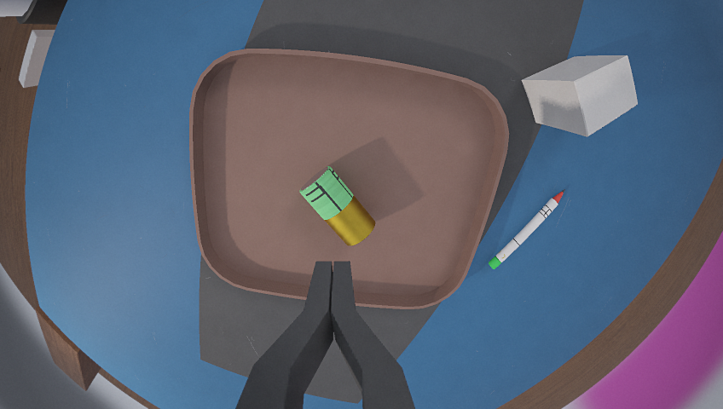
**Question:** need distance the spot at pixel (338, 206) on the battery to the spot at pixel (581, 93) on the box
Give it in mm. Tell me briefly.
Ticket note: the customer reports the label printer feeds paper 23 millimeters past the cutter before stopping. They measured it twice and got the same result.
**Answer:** Somewhere around 165 millimeters.

